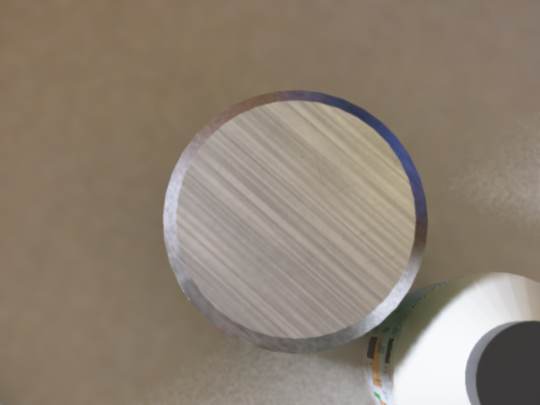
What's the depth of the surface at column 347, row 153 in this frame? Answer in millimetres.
The surface at column 347, row 153 sits 258 millimetres from the camera.
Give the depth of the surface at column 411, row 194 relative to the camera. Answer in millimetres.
Relative to the camera, the surface at column 411, row 194 sits at a depth of 257 millimetres.
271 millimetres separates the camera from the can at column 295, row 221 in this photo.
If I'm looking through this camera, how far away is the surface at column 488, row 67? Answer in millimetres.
The depth of the surface at column 488, row 67 is 397 millimetres.
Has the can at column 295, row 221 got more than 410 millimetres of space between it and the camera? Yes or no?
no
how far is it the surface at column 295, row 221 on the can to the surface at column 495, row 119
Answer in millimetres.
Taking depth into account, the surface at column 295, row 221 on the can and the surface at column 495, row 119 are 157 millimetres apart.
